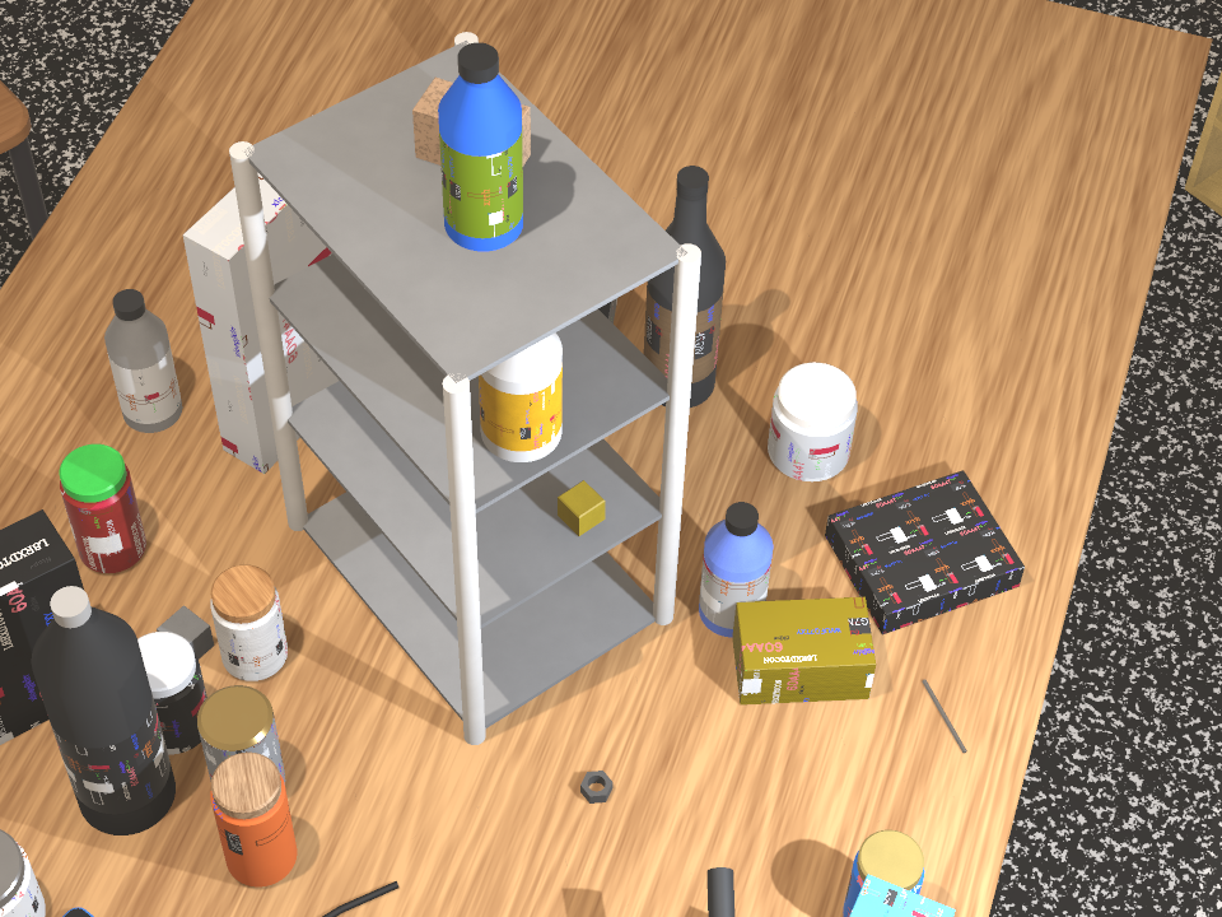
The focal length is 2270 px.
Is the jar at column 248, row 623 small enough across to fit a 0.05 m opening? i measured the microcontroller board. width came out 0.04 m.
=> No.
